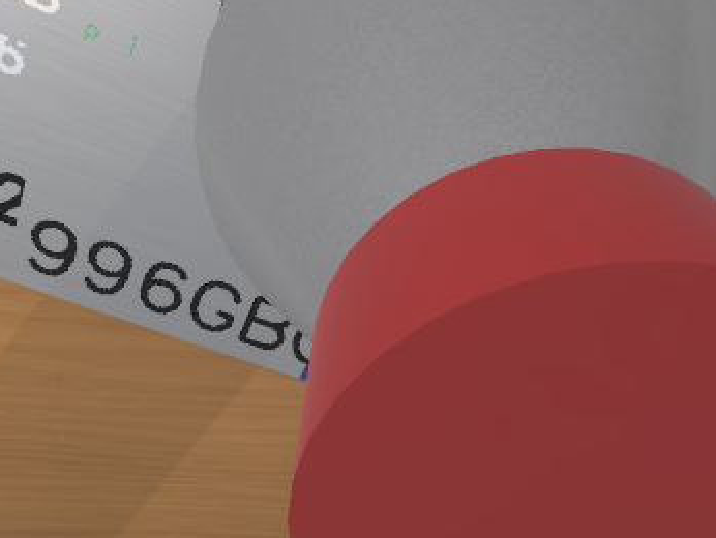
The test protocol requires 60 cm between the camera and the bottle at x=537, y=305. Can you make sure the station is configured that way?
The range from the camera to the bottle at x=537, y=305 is 2.6 cm.
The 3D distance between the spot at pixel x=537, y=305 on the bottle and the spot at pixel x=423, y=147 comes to 2.1 cm.
